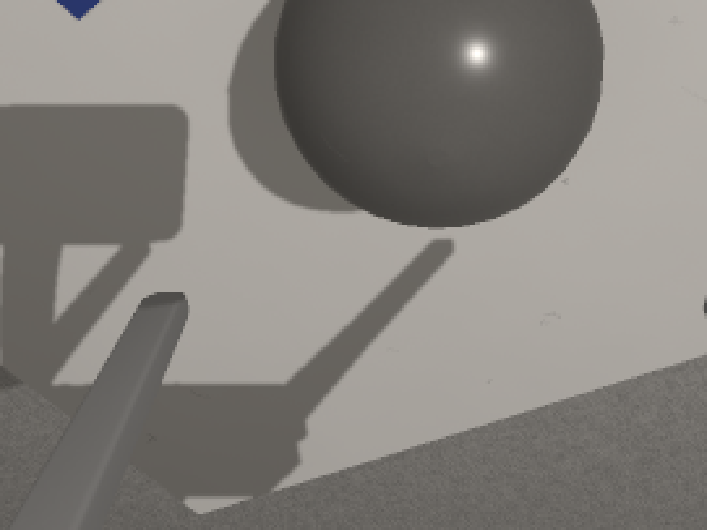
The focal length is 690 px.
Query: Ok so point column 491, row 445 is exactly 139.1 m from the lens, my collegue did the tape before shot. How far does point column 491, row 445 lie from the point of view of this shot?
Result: That 139.1 m doesn't fit this picture. I'd estimate 139.1 cm.
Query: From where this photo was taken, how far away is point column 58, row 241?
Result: 21.4 cm
